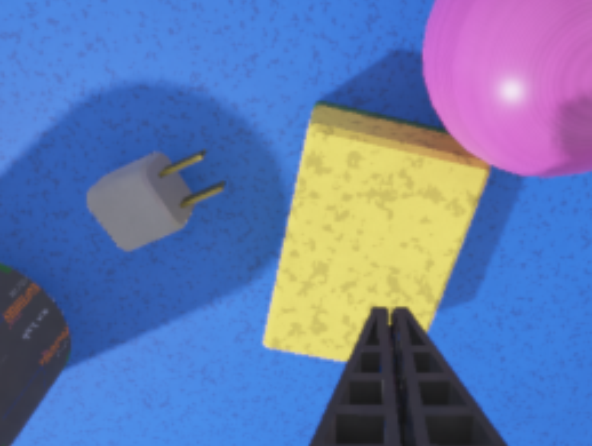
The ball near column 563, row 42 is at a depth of 0.094 metres.
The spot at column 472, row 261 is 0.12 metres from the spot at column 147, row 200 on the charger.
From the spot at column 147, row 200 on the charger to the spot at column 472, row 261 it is 0.12 metres.
